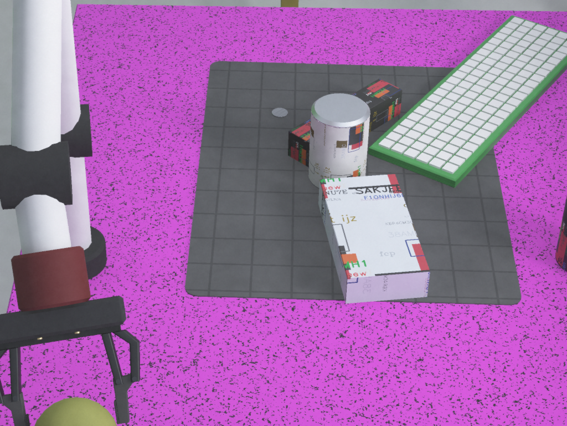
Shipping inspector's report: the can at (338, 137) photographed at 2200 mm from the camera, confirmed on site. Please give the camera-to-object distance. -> 2200 mm.
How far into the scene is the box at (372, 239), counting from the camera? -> Depth: 2097 mm.
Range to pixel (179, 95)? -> 2513 mm from the camera.
